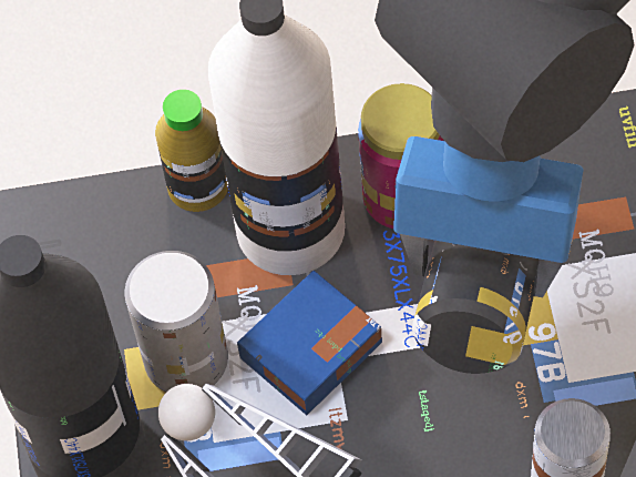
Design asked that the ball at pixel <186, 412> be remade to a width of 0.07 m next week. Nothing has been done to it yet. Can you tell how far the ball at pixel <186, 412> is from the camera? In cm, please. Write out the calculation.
True span: about 3.8 cm
Edges: (167, 392), (206, 432)
Apparent span = sqrt((206 - 167)^2 + (432 - 392)^2) = 56 px
Focal length: about 2190 px
Depth = focal length * true span / apparent span = 2190 * 3.8 / 56 = 148.6 cm
